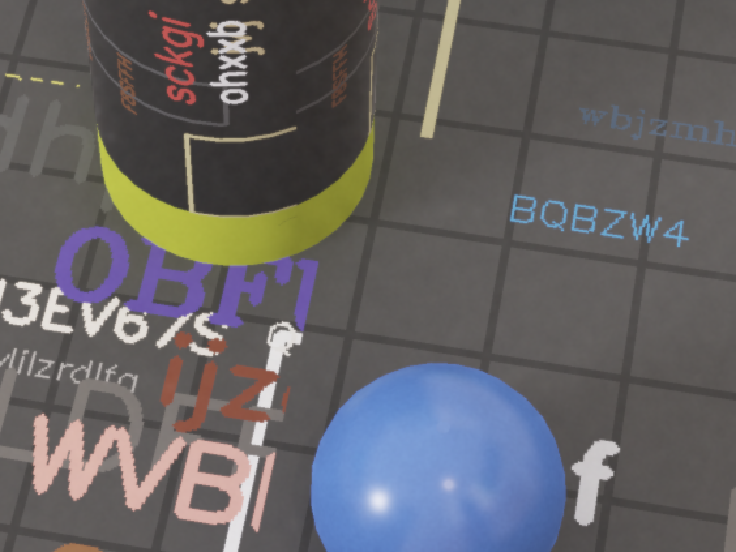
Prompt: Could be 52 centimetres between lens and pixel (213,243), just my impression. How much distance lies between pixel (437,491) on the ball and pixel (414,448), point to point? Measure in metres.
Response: 0.007

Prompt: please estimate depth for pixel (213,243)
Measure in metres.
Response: 0.447

